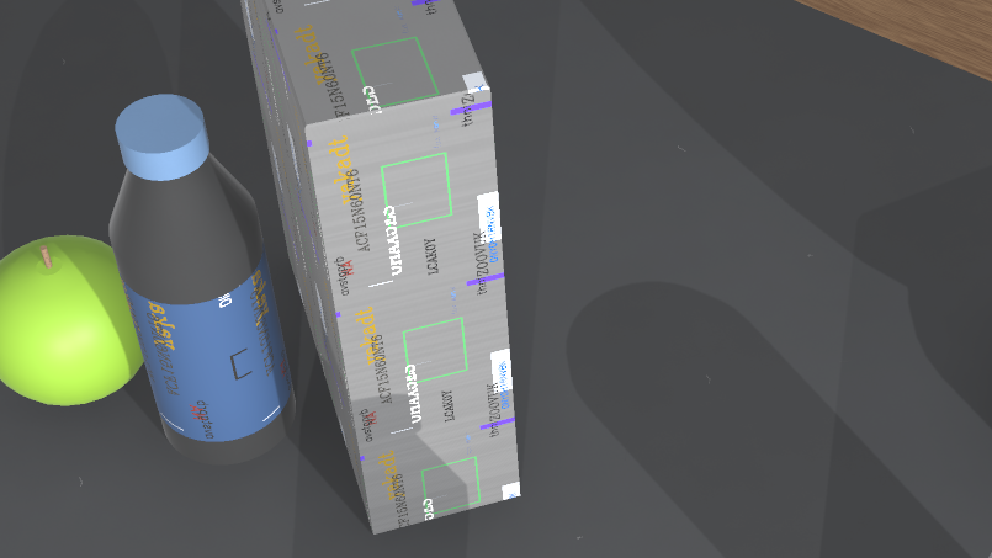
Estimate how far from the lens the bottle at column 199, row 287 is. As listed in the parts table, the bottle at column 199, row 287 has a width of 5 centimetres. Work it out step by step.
Real span ≈ 5.0 cm, as given
Opposite edges: (125, 296), (266, 261)
Span in the image = sqrt((266 - 125)^2 + (296 - 261)^2) = 145 px
Focal length ≈ 2030 px
Distance = focal length * real span / span in the image = 2030 * 5.0 / 145 = 70.0 cm
